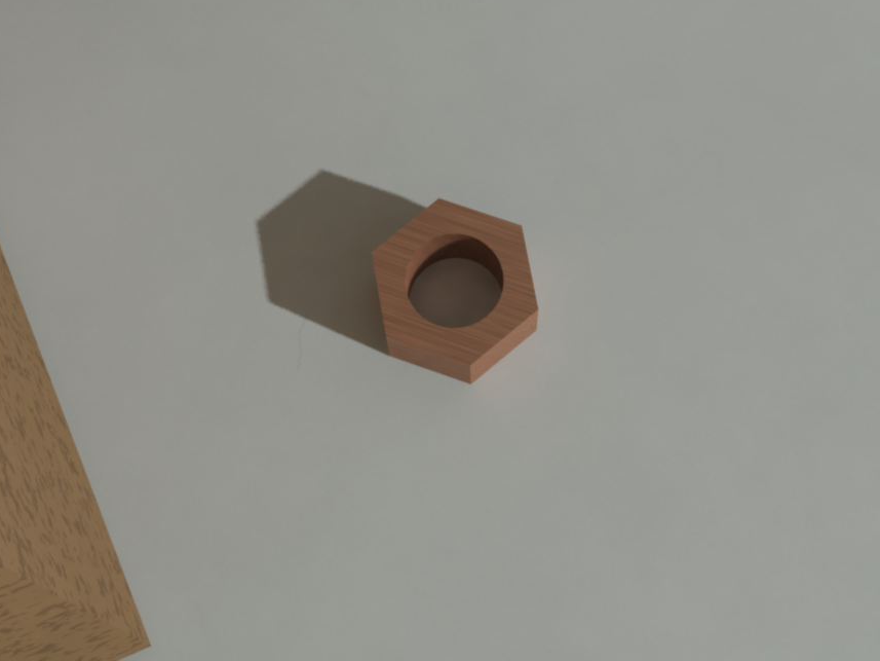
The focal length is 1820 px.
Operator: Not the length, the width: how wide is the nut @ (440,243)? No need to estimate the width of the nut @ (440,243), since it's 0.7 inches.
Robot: 0.7 inches
